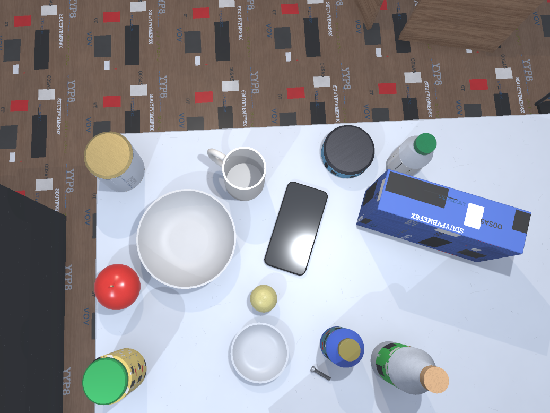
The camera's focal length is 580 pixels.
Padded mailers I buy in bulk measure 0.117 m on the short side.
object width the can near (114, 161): 0.07 m
